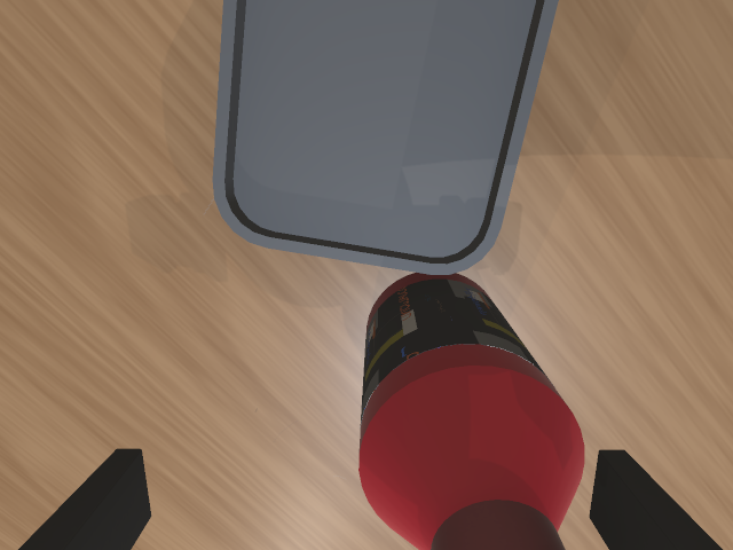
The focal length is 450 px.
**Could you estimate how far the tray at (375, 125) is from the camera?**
192 millimetres

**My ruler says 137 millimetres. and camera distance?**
137 millimetres

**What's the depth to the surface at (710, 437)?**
168 millimetres

